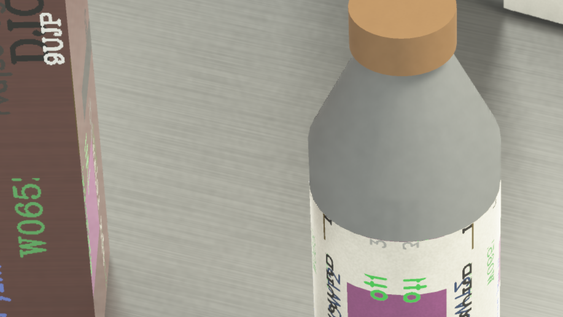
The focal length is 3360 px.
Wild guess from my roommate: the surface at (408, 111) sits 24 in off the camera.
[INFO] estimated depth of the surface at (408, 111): 36.6 in.
